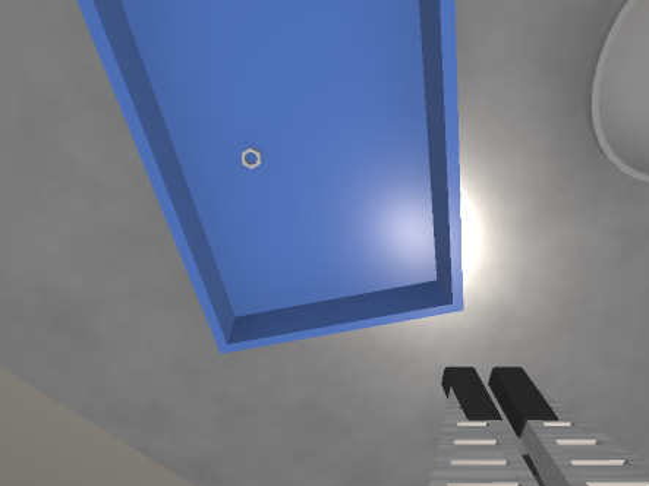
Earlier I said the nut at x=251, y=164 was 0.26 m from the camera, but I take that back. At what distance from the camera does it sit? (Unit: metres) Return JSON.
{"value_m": 0.182}
